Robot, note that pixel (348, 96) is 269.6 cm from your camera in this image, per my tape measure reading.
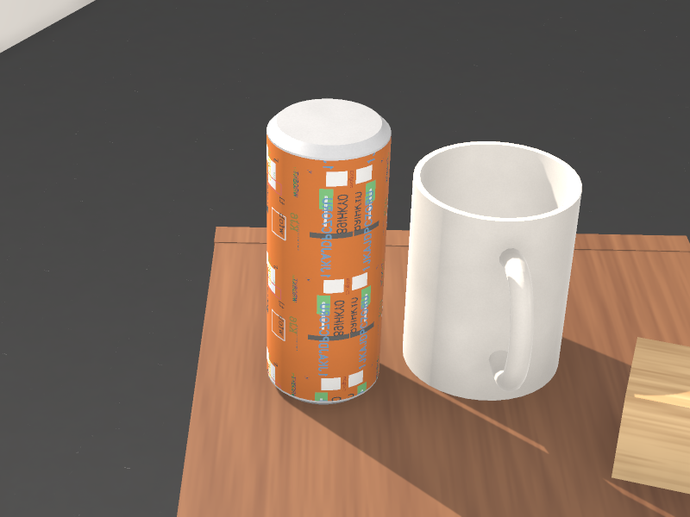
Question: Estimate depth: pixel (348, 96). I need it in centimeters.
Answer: 269.6 centimetres

